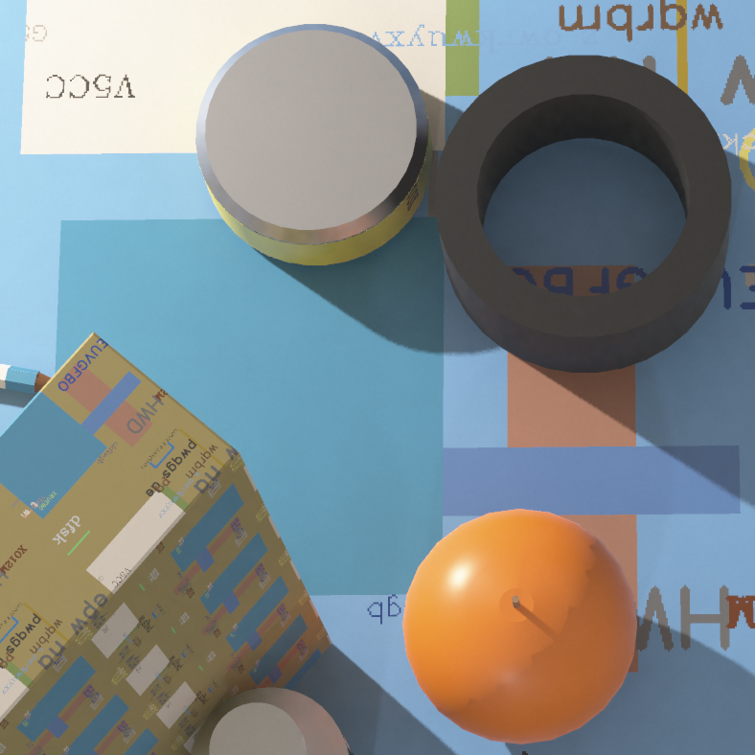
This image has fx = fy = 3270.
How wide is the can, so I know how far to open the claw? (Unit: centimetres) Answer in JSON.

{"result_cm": 8.4}

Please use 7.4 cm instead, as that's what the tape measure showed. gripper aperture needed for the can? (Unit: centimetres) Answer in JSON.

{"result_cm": 7.4}

